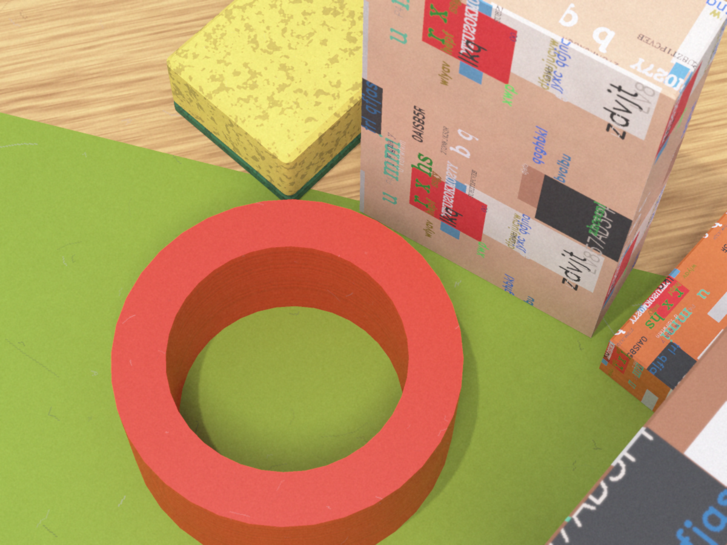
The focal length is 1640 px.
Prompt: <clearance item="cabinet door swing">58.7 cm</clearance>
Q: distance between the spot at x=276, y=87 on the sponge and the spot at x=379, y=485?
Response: Approximately 15.3 cm.

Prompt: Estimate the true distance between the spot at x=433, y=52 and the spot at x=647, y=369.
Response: That's roughly 13.6 cm.

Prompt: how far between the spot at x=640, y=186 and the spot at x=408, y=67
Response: roughly 7.7 cm

